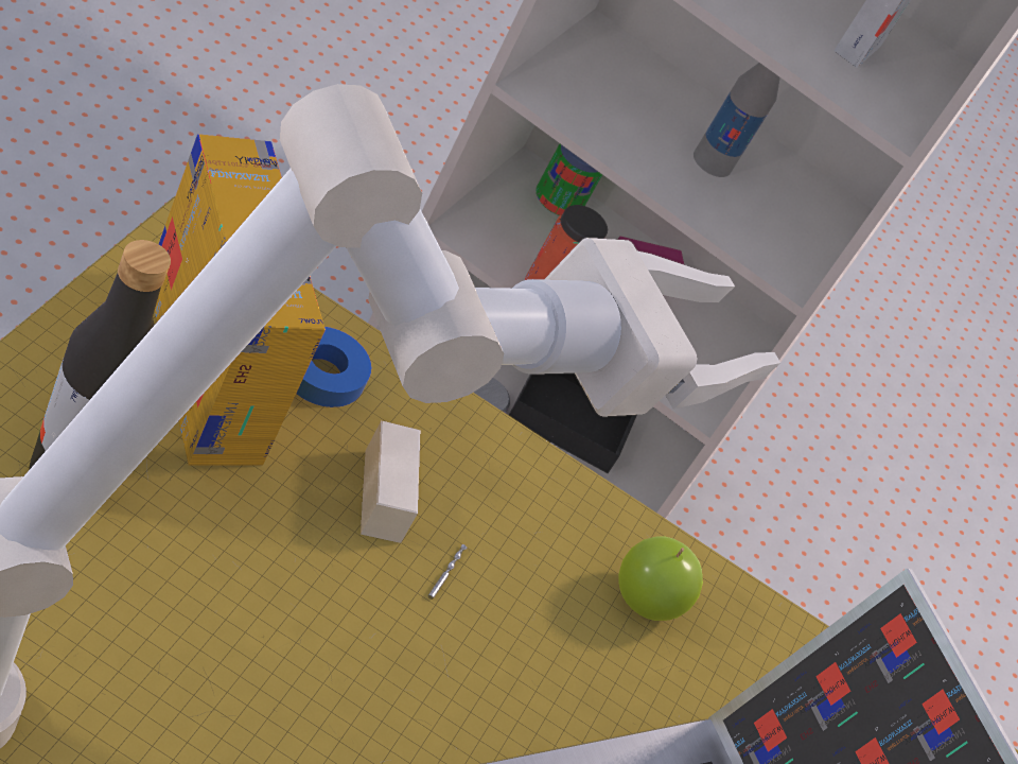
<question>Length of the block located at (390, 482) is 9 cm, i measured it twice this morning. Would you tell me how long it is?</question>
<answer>9 cm.</answer>
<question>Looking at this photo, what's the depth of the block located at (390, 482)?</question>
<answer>134 cm.</answer>
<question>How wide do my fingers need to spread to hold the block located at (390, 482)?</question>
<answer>4 cm.</answer>
